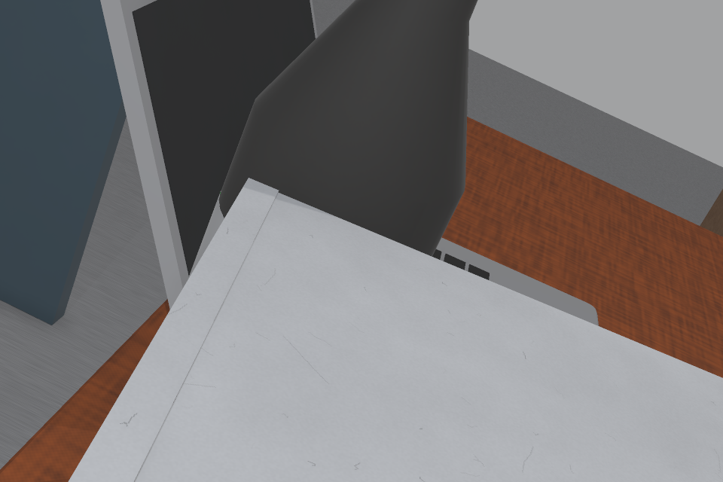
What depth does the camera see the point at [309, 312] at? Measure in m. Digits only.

0.243

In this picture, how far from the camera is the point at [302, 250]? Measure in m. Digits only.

0.27

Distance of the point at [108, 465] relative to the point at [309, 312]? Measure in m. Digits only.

0.081

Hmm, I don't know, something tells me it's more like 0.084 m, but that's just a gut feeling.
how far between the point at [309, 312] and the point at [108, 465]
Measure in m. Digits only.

0.081

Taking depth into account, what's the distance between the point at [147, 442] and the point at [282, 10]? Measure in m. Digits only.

0.47

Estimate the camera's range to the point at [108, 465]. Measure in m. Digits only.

0.172

